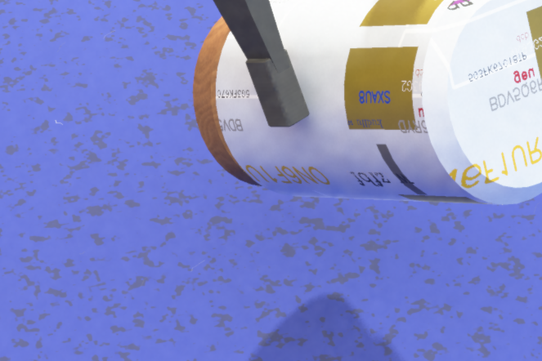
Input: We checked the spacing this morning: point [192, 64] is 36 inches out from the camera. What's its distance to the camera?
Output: The depth is 36 inches.
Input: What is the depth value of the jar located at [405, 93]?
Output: Depth: 28.7 inches.
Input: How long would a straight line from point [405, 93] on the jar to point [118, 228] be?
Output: It comes to 6 inches.
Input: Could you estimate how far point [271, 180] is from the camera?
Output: That's 31.4 inches.
